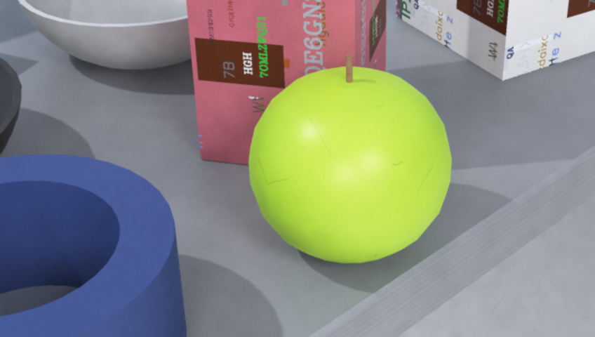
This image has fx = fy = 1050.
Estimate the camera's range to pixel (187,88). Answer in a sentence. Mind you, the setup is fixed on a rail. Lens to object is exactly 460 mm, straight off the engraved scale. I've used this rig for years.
That's given as 460 mm.

